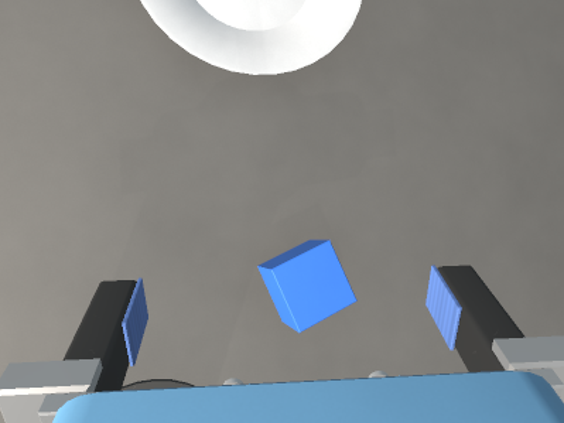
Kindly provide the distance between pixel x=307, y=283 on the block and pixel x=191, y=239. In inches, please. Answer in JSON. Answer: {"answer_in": 2.8}
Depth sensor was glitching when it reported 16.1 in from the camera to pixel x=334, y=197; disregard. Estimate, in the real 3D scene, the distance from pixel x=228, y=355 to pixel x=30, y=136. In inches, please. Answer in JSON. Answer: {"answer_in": 6.3}
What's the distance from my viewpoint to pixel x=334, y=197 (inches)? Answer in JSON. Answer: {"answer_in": 11.1}
